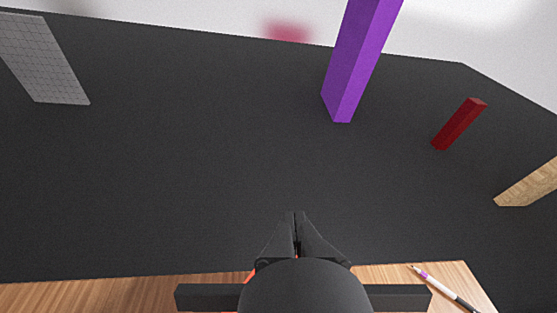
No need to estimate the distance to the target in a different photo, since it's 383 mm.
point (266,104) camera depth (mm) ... 2251
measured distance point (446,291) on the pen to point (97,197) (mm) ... 1621
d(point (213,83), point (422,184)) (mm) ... 2329
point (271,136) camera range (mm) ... 1871
